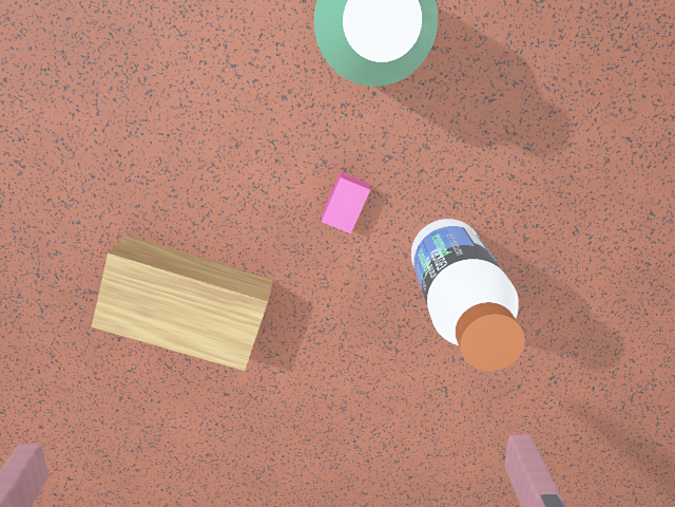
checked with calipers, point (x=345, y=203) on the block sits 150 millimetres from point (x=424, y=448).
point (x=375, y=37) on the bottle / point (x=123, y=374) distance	225 millimetres.
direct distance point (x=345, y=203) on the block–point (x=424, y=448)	150 millimetres.
